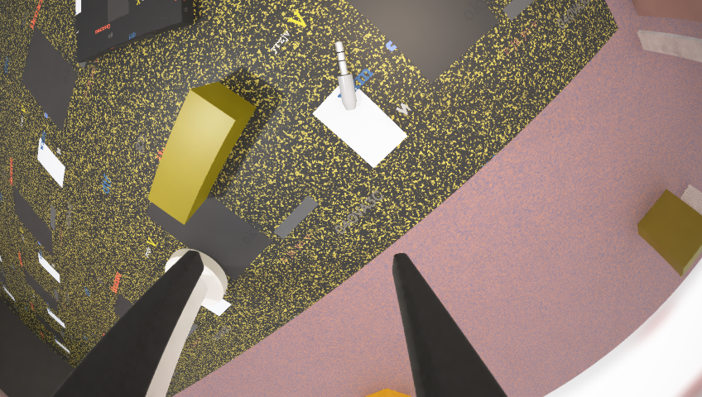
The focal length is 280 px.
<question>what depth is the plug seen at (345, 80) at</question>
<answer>about 223 millimetres</answer>
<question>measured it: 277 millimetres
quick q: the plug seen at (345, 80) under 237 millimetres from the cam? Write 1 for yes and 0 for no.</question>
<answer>0</answer>
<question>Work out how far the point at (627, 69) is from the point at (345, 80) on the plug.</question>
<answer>about 1953 millimetres</answer>
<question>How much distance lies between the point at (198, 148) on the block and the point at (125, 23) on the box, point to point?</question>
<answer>about 197 millimetres</answer>
